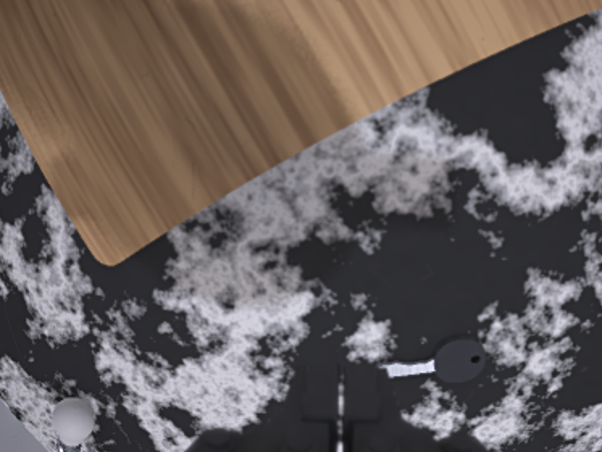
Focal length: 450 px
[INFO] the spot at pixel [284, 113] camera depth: 0.144 m
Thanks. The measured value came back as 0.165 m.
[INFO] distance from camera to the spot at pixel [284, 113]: 0.165 m
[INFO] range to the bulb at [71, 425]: 0.207 m
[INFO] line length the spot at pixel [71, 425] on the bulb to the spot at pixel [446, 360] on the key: 0.201 m
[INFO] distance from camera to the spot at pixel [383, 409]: 0.097 m
